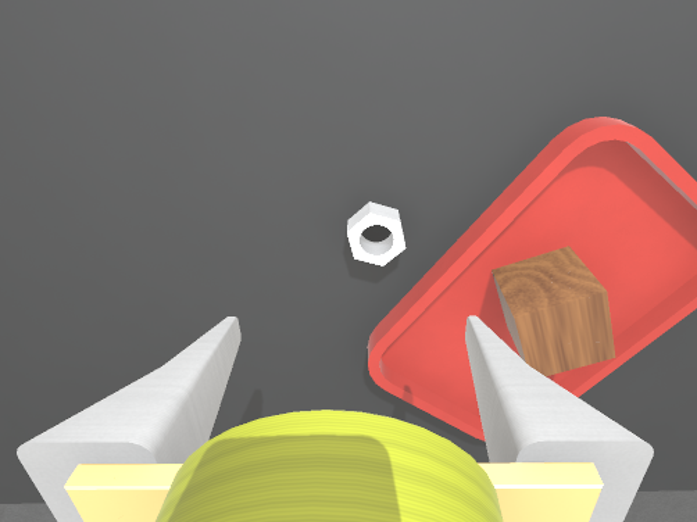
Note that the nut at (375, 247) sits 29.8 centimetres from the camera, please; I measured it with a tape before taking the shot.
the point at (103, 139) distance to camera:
27.6 centimetres.
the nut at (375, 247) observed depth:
29.8 centimetres.
